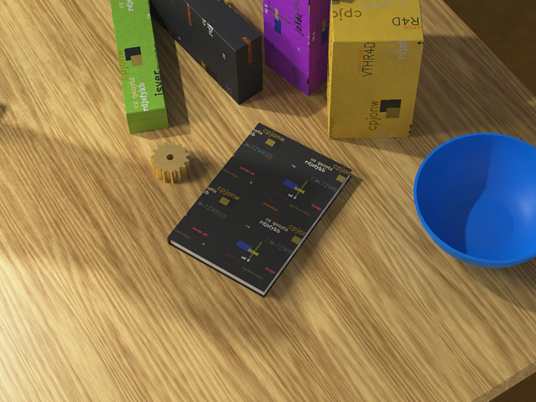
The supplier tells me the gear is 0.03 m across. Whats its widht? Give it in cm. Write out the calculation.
Actual size = 3.0 cm, as given
There's nothing to calculate: the width is 3.0 cm.
